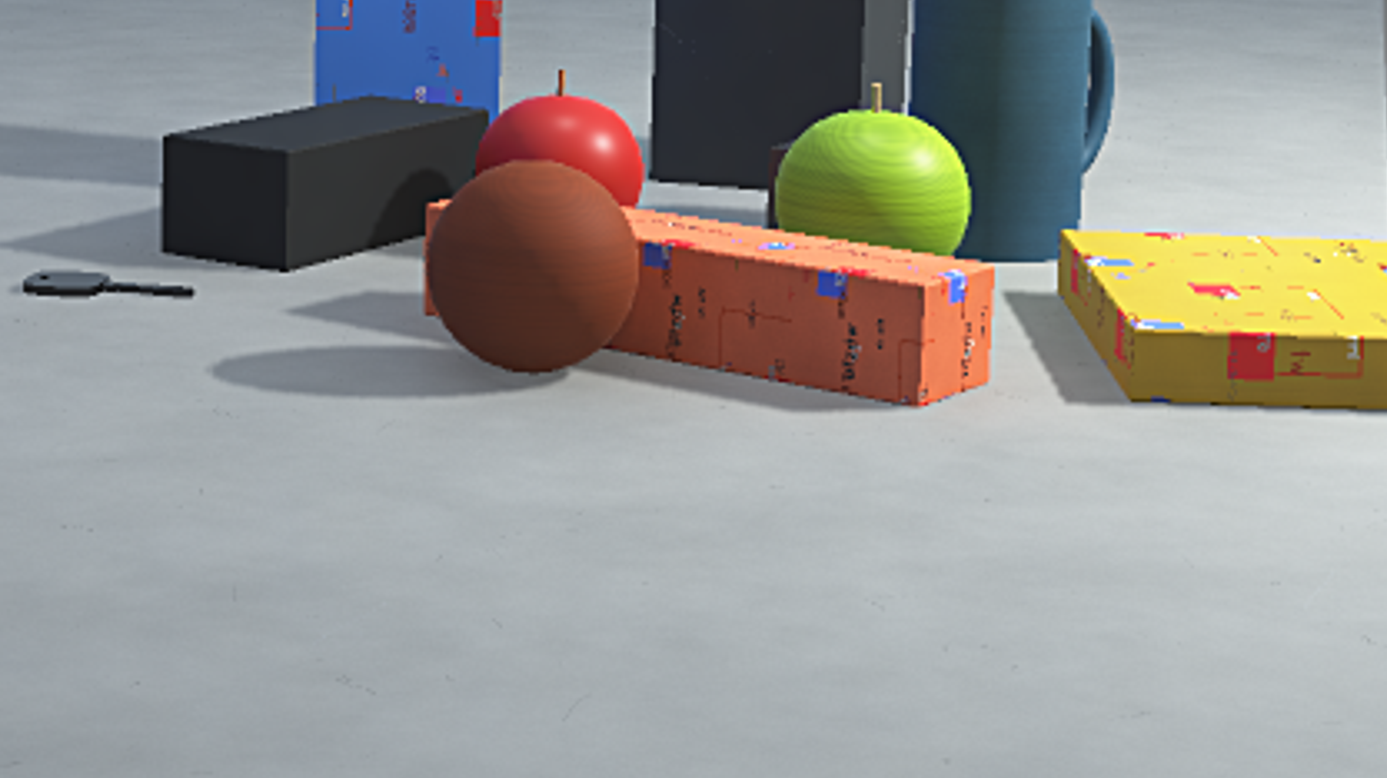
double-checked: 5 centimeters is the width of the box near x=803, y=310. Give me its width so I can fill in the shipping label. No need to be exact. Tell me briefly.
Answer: For the box near x=803, y=310, the width is 5 centimeters.
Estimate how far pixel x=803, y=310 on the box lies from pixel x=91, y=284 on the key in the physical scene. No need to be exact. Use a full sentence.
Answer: In the real scene, pixel x=91, y=284 on the key and pixel x=803, y=310 on the box are separated by 27 centimeters, point to point.
